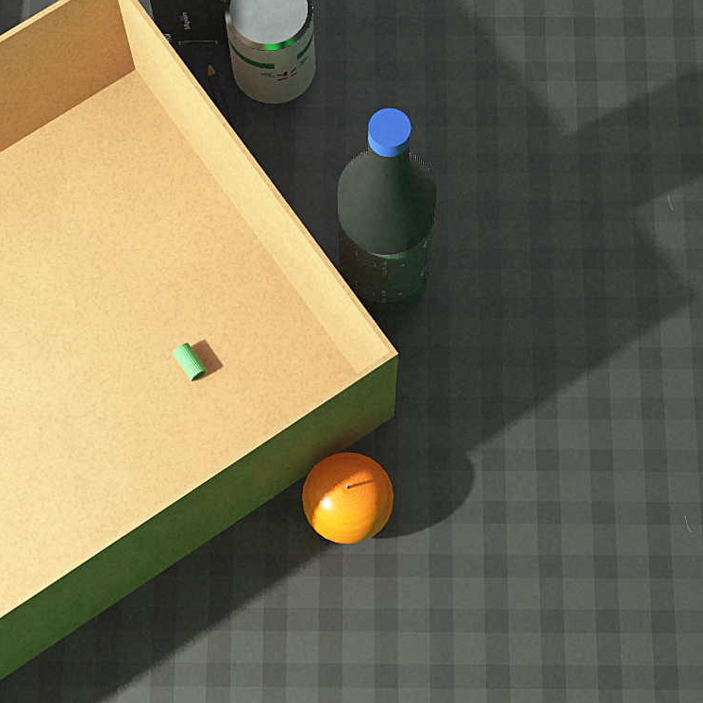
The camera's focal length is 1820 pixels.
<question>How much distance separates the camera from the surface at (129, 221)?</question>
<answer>Approximately 1.58 meters</answer>
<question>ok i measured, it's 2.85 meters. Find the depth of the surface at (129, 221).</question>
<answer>2.85 meters</answer>
